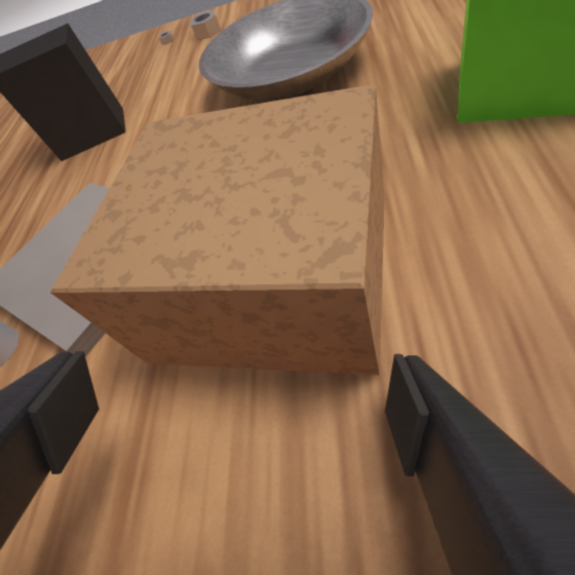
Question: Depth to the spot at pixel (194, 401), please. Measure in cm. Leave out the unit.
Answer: 12

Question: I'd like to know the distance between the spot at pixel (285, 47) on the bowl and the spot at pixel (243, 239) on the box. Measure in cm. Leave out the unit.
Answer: 19.5

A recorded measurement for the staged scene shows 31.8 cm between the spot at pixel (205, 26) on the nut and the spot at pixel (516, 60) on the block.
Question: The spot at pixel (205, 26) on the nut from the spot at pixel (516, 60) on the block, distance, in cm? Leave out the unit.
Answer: 31.8

